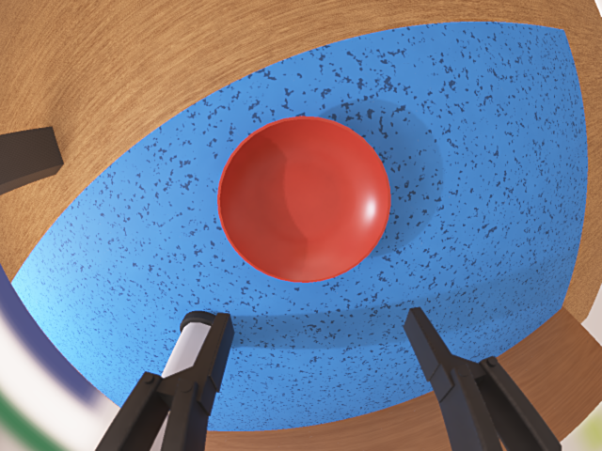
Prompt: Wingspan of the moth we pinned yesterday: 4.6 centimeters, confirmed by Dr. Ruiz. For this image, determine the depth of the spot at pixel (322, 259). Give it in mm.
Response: Around 290mm

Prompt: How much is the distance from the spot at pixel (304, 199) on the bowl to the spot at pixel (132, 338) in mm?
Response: Around 472mm

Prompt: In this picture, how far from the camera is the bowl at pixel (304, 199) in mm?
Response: Around 278mm

